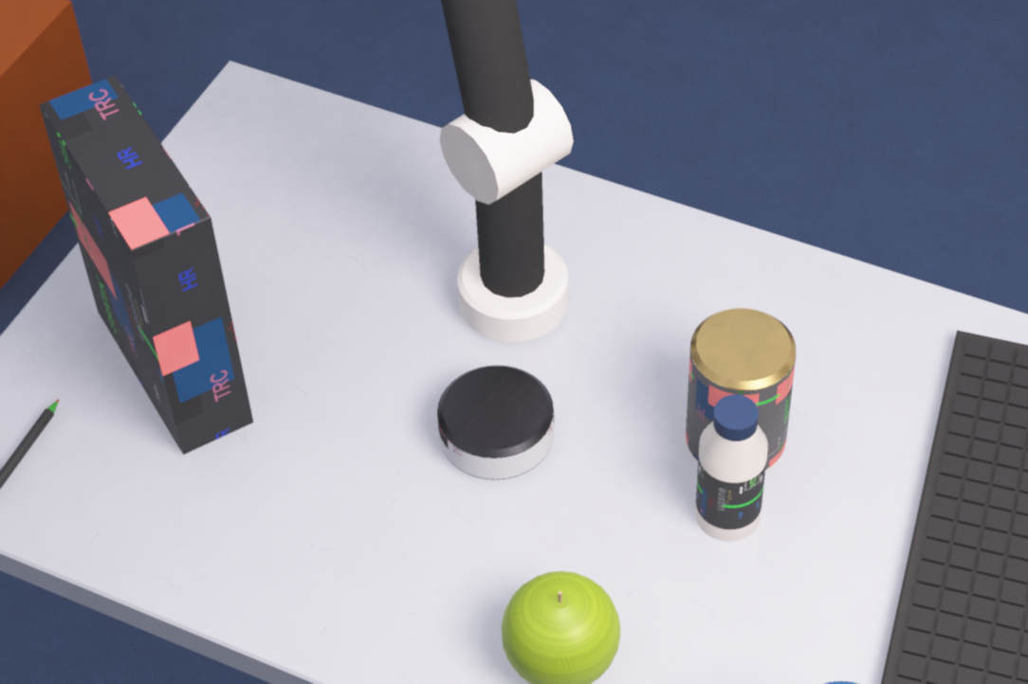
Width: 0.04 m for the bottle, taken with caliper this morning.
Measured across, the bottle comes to 0.04 m.
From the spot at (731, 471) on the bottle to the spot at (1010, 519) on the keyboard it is 0.19 m.
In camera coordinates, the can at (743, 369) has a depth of 1.24 m.
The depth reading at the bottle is 1.21 m.
